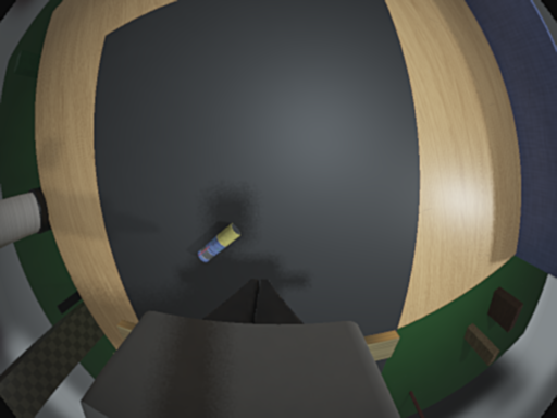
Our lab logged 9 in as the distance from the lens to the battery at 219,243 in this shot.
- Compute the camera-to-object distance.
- 9 in
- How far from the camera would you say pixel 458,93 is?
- about 7.6 in
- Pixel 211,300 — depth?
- about 10.4 in
